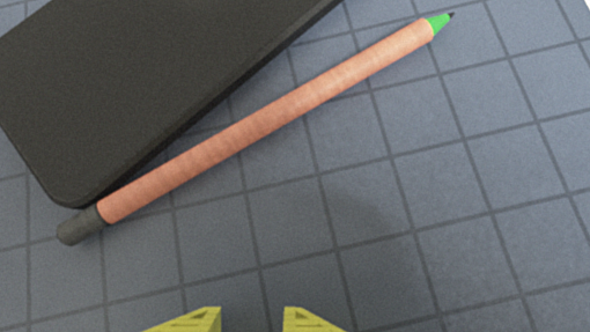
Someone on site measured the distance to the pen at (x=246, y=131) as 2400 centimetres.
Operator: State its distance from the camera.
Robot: That 2400 centimetres doesn't fit this picture. I'd estimate 11.5 centimetres.
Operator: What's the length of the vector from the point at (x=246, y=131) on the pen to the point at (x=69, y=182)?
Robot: They're about 5.5 centimetres apart.
